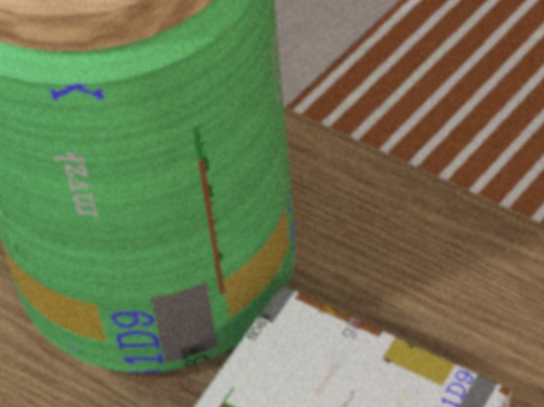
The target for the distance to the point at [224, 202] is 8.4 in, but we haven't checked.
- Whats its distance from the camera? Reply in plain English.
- 15.5 in, roughly.
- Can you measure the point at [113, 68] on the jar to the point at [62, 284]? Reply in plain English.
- About 3.4 in.
